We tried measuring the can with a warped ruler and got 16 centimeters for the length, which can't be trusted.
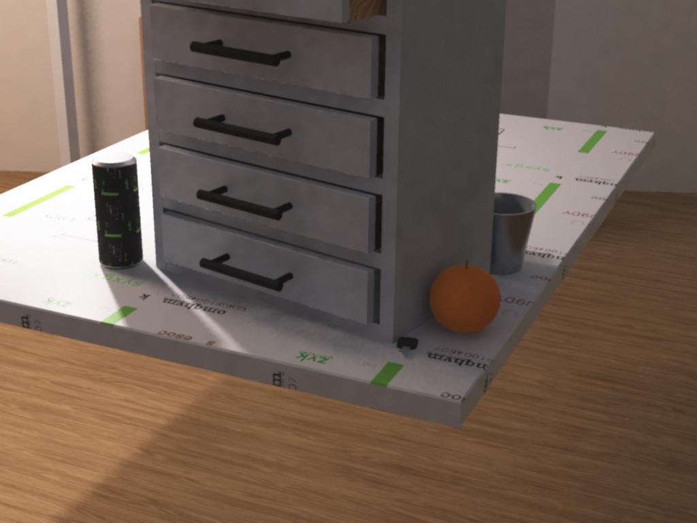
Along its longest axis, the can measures 14 centimeters.
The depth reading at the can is 132 centimeters.
